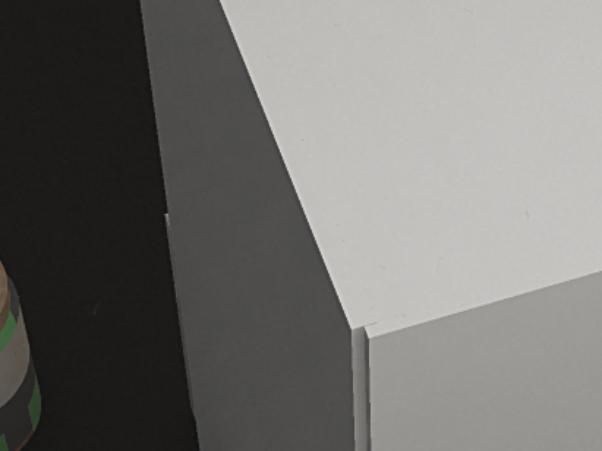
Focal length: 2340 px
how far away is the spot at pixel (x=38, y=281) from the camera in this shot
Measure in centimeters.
about 121.1 cm
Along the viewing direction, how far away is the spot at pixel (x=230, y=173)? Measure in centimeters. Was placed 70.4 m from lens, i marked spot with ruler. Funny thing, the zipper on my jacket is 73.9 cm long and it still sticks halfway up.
70.4 m can't be right. It looks like about 70.4 cm.
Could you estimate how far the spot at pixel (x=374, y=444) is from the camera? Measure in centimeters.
about 60.6 cm
